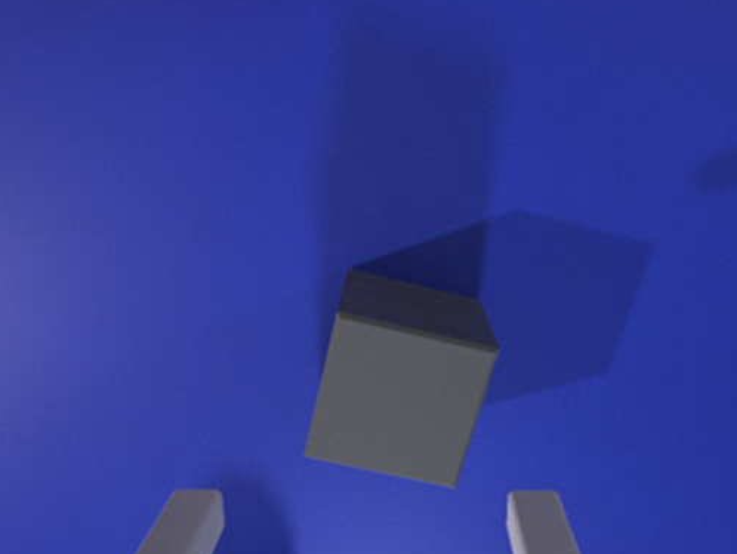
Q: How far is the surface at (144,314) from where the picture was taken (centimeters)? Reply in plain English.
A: Roughly 24.6 cm.
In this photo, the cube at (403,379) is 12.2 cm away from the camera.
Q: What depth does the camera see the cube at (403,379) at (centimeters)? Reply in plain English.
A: It's 12.2 cm away.
